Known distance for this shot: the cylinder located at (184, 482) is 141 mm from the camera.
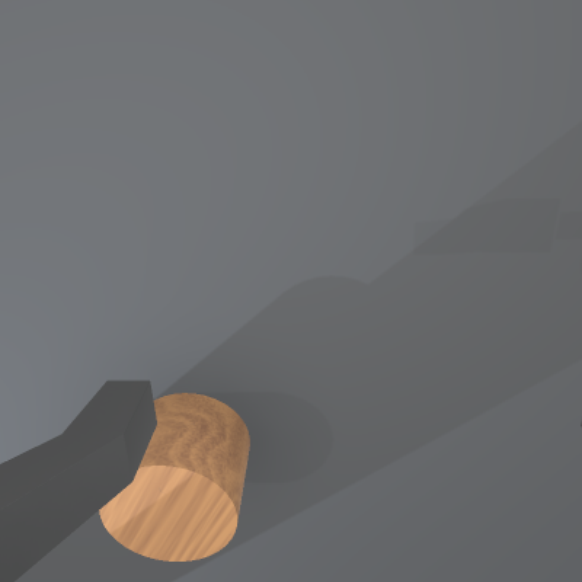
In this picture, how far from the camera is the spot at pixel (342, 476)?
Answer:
180 mm
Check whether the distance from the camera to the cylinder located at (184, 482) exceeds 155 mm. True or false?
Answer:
false
